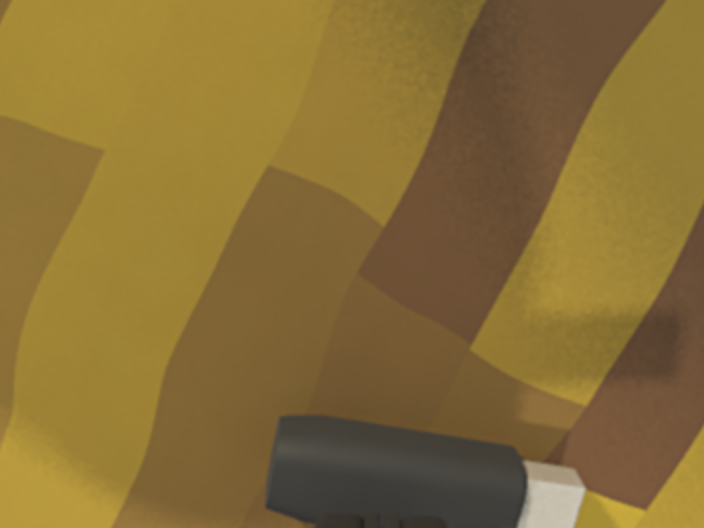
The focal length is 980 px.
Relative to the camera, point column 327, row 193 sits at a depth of 14.1 cm.
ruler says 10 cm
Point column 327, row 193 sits 10 cm from the camera.
